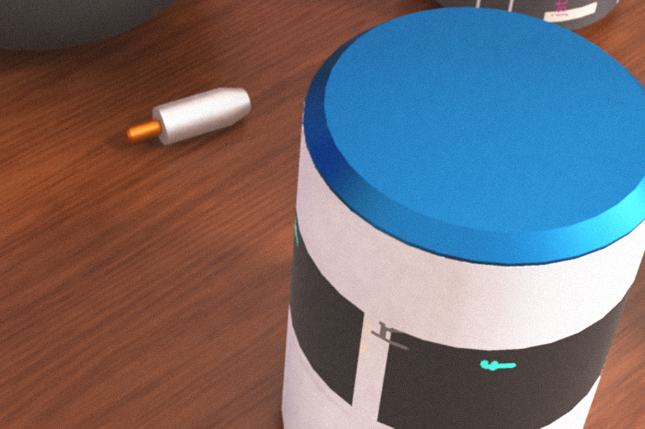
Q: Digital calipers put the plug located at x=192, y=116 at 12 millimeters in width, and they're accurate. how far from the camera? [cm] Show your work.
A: Real span ≈ 1.2 cm (your figure)
Endpoints: (181, 99), (193, 136)
Apparent span = √((193 - 181)² + (136 - 99)²) = 39 px
Focal length ≈ 1340 px
Depth = focal length × real span / apparent span = 1340 × 1.2 / 39 = 41.2 cm
